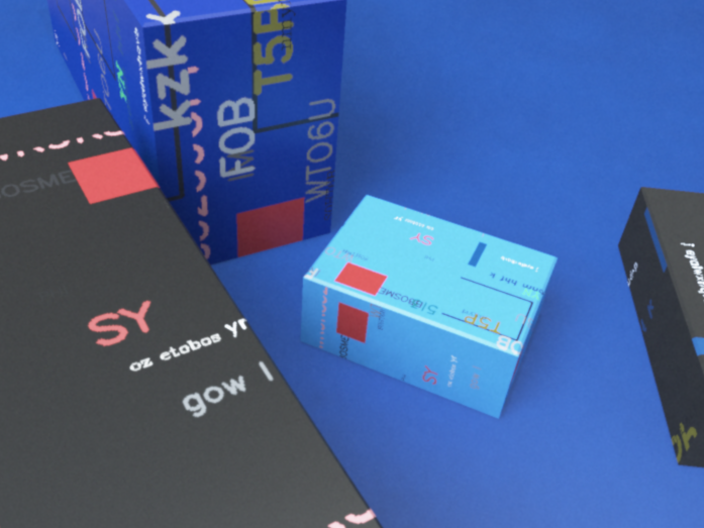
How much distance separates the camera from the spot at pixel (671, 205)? 267mm
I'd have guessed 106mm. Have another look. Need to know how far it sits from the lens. 267mm
